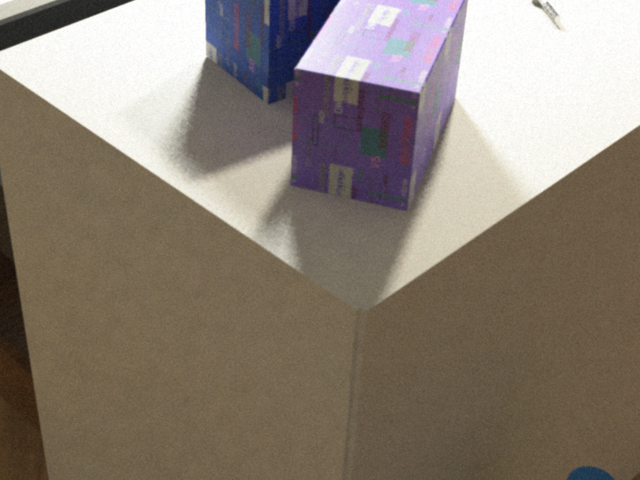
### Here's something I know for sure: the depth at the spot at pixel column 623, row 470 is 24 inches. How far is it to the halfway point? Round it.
12 inches

